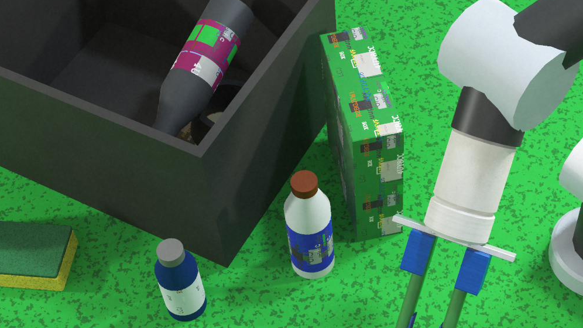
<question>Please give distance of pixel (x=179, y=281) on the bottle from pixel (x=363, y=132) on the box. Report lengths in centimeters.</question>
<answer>26.4 centimeters.</answer>
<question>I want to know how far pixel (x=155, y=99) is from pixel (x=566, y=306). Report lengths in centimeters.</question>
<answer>61.9 centimeters.</answer>
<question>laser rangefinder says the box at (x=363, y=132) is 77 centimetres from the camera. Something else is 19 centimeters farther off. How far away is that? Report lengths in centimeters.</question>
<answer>96 centimeters.</answer>
